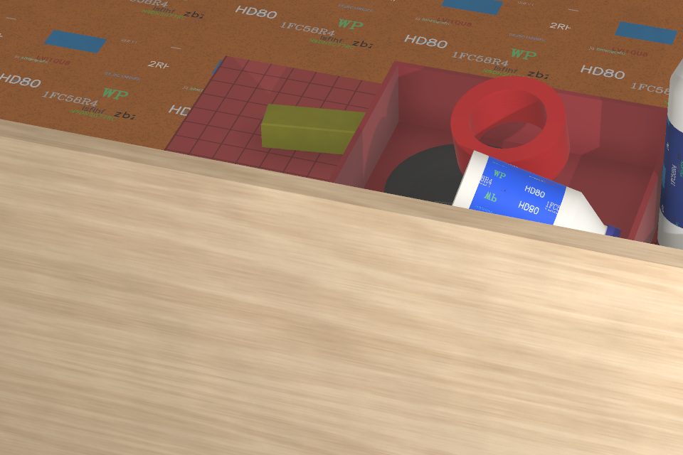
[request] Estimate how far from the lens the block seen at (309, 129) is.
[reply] 2.41 m
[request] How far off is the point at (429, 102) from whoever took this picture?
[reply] 2.43 m
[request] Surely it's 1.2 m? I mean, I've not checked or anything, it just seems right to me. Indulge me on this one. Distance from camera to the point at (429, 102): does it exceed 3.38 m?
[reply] nope
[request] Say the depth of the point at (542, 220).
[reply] 2.2 m
